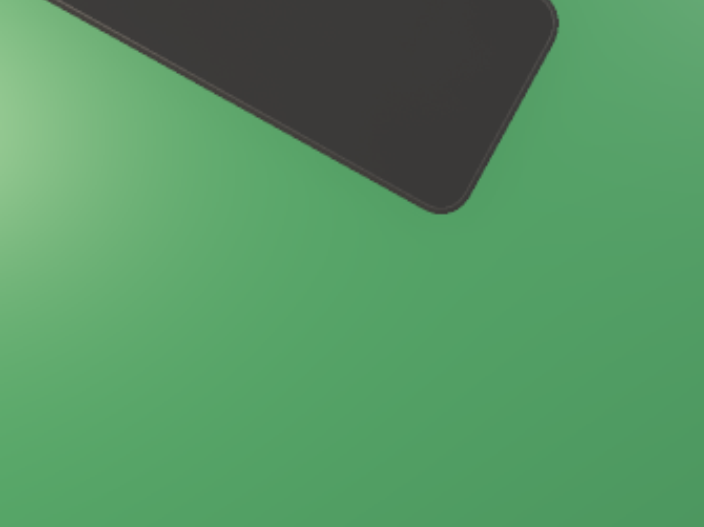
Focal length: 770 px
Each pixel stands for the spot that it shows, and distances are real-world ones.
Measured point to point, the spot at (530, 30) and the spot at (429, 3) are 3 cm apart.
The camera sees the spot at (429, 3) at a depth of 22.6 cm.
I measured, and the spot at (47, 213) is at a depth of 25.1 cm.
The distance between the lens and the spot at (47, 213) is 25.1 cm.
